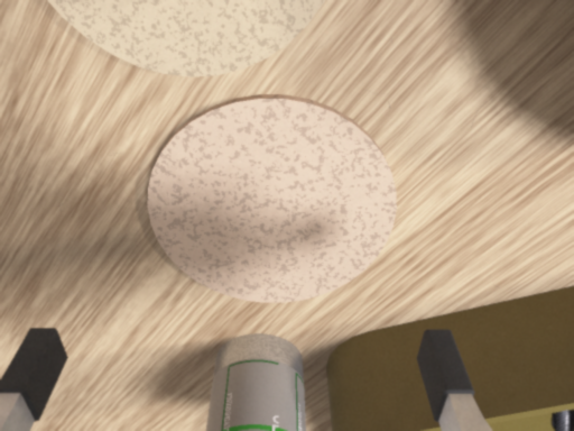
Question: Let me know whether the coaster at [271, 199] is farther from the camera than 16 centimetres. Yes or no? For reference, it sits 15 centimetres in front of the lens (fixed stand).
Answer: No.

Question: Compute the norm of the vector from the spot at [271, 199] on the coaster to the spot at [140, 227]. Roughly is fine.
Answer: 5 centimetres.

